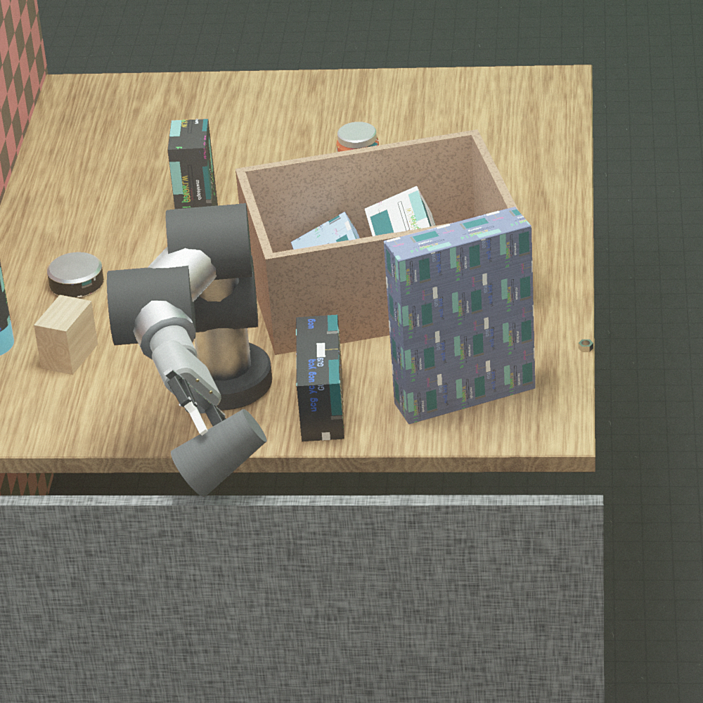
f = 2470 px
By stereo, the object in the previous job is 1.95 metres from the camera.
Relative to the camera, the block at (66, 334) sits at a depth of 3.6 metres.
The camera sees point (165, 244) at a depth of 3.91 metres.
